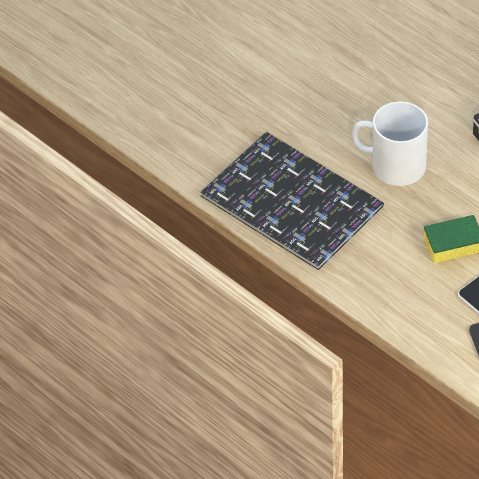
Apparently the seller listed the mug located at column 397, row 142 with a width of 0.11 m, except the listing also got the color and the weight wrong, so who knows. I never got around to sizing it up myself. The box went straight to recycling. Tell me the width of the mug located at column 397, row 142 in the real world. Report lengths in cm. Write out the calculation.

Distance from the camera ≈ 383.1 cm
Edges: (372, 161), (427, 125)
Apparent span = √((427 - 372)² + (161 - 125)²) = 66 px
Focal length ≈ 2330 px
Real span = distance from the camera × apparent span / focal length = 383.1 × 66 / 2330 = 10.9 cm
